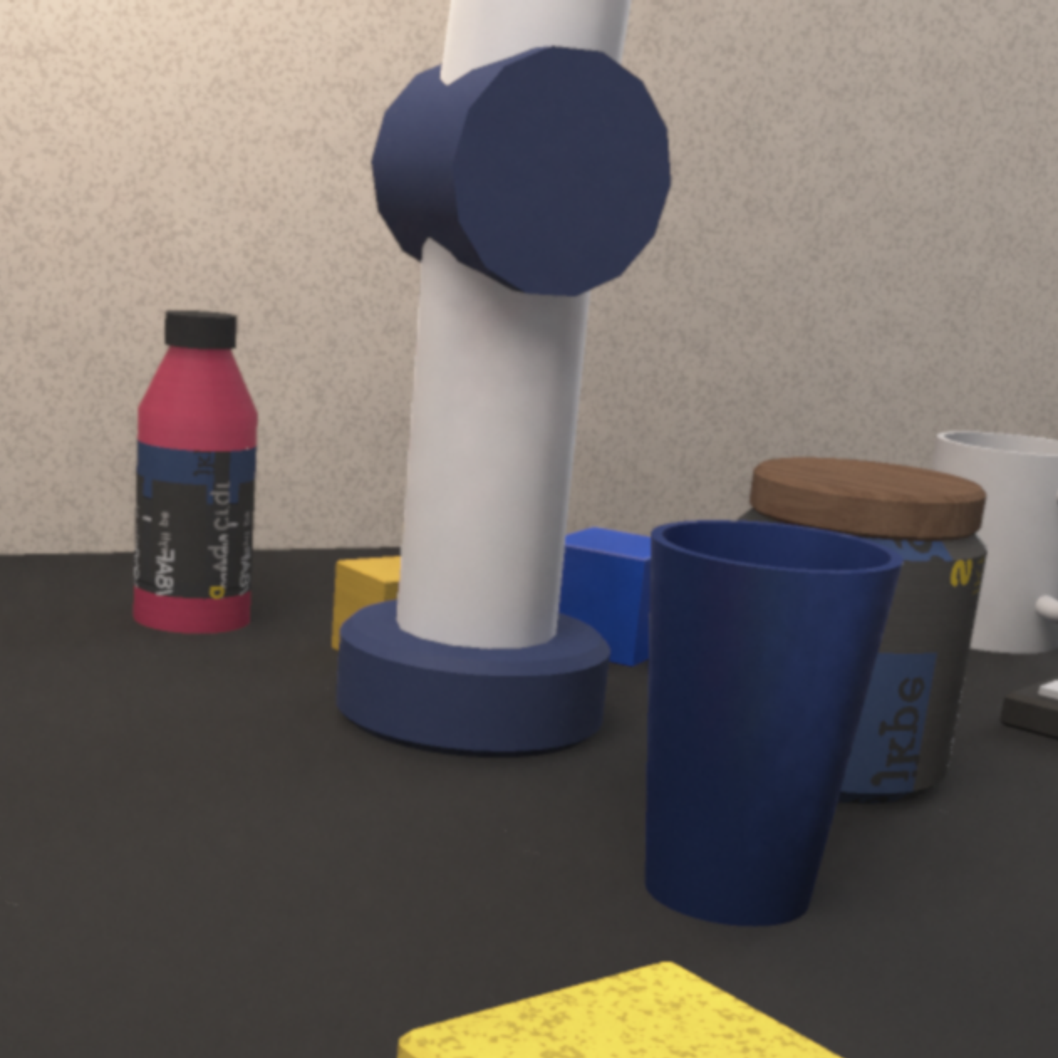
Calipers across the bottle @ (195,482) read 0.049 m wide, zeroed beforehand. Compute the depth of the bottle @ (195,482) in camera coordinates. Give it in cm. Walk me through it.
Real size = 4.9 cm (as stated)
Edges: (137, 469), (256, 474)
Apparent size = √((256 - 137)² + (474 - 469)²) = 119 px
Focal length ≈ 1710 px
Depth = focal length × real size / apparent size = 1710 × 4.9 / 119 = 70.4 cm
